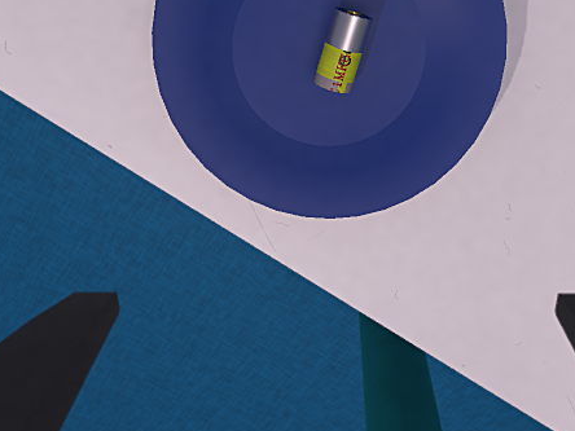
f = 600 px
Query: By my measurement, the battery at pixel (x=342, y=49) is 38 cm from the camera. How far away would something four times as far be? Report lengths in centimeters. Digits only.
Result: 152
